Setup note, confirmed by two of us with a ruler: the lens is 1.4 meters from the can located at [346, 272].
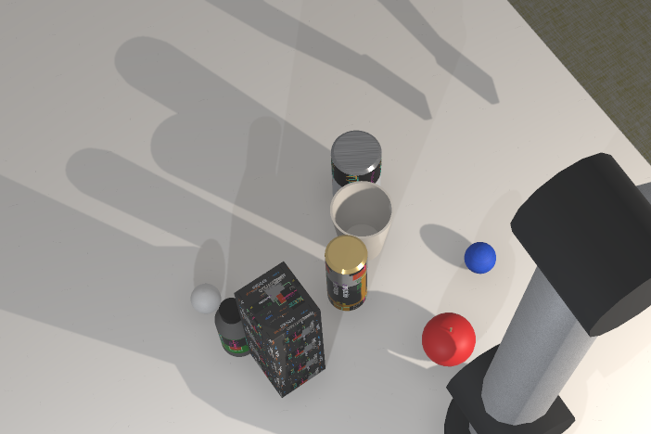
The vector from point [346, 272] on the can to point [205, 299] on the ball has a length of 0.21 meters.
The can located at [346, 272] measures 0.05 meters across.
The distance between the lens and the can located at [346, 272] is 1.4 meters.
